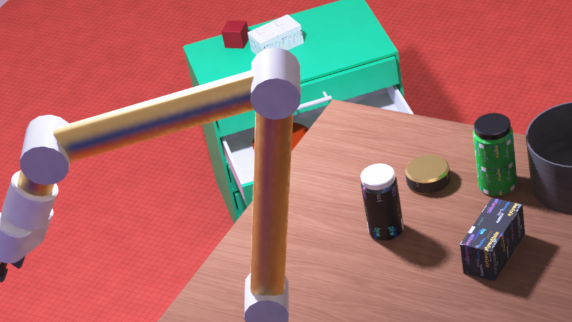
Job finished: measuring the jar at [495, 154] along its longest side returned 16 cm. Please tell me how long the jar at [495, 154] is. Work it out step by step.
Physical size = 16.0 cm (as stated)
Answer: 16.0 cm
